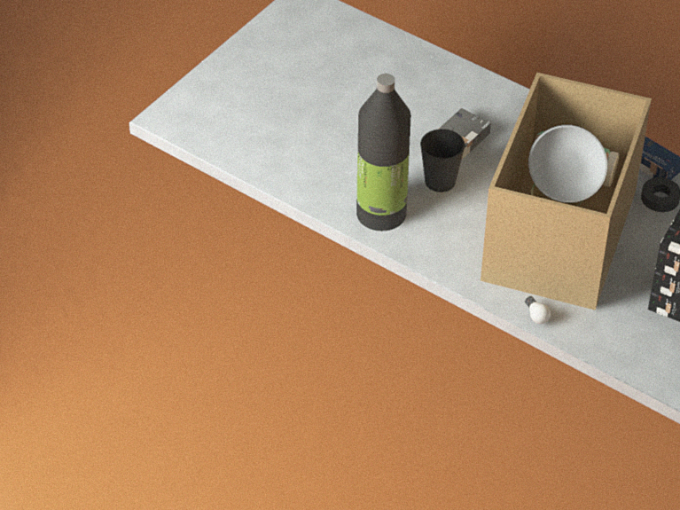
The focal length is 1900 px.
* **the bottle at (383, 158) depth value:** 3.16 metres
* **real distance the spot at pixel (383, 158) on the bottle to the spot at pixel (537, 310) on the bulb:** 0.36 metres
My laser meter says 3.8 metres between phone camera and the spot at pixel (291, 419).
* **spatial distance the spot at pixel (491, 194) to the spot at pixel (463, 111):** 0.44 metres
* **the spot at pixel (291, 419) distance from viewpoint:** 3.8 metres
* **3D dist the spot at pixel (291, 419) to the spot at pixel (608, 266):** 0.86 metres
